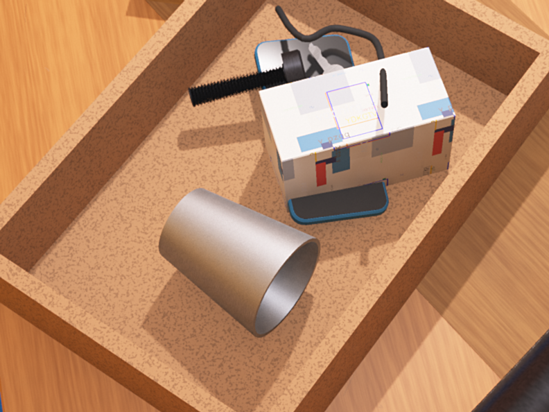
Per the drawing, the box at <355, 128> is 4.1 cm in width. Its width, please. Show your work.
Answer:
Physical size = 4.1 cm (given)
No estimate is needed, so the answer is 4.1 cm.
